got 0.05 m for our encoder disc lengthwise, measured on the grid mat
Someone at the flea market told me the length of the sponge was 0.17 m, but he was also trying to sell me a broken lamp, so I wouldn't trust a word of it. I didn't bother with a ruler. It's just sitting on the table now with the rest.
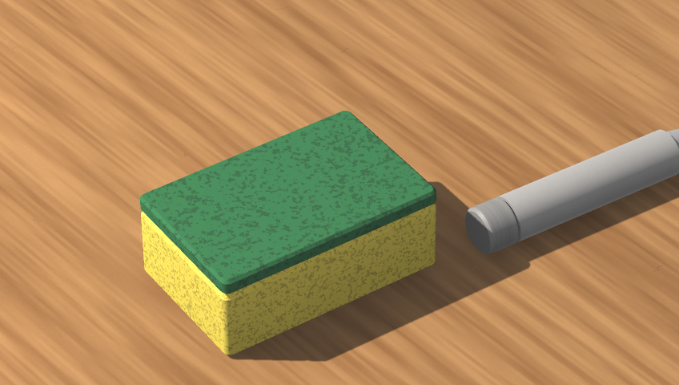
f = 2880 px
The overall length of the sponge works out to 0.1 m.
